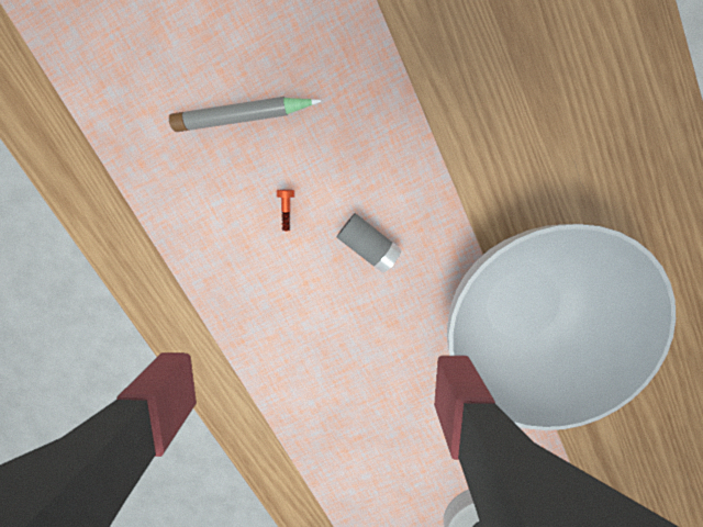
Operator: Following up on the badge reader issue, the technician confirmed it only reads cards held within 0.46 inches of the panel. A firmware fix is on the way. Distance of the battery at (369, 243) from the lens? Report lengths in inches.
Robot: 11.6 inches.
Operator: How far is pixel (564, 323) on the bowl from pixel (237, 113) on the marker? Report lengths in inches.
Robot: 13 inches.
